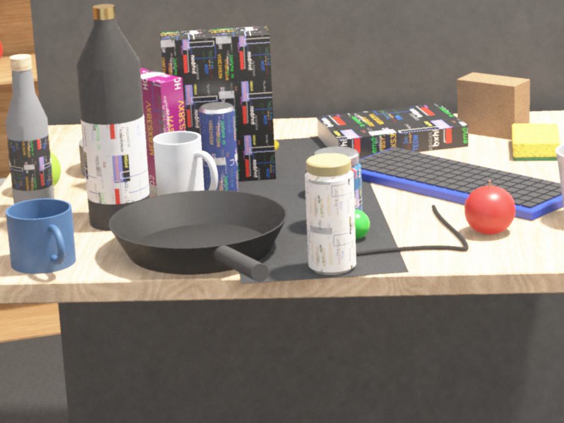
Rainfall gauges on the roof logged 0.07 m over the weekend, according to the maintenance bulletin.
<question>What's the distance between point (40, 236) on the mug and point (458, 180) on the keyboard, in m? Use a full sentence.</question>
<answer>Taking depth into account, point (40, 236) on the mug and point (458, 180) on the keyboard are 0.63 m apart.</answer>
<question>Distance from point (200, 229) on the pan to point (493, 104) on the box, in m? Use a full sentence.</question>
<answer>Going straight from point (493, 104) on the box to point (200, 229) on the pan covers 0.61 m.</answer>
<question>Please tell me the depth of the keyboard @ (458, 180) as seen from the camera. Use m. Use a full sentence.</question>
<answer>The camera sees the keyboard @ (458, 180) at a depth of 2.43 m.</answer>
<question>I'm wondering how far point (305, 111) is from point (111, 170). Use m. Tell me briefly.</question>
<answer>Point (111, 170) and point (305, 111) are 0.66 m apart.</answer>
